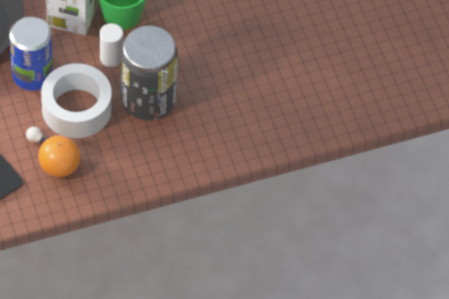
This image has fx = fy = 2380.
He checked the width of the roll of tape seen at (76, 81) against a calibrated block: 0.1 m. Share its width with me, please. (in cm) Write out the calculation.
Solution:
True size = 10.0 cm (your figure)
So the width is 10.0 cm.
